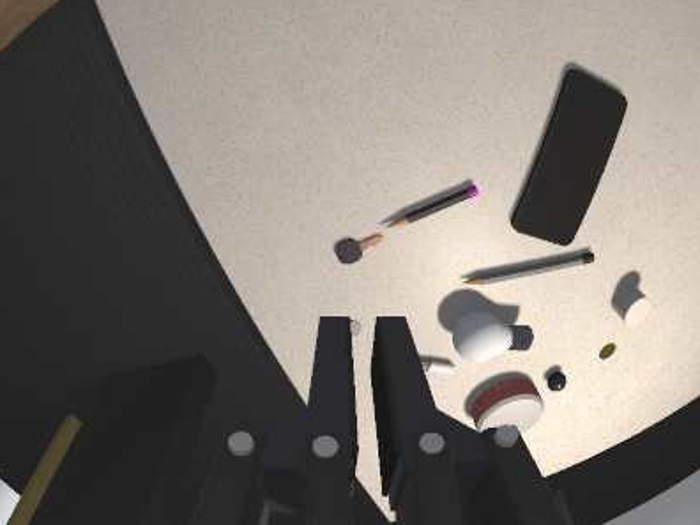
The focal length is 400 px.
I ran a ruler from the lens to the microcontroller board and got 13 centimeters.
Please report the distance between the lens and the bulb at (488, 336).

34.1 centimeters

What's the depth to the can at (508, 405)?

40.5 centimeters

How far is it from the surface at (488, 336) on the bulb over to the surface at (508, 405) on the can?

12.5 centimeters

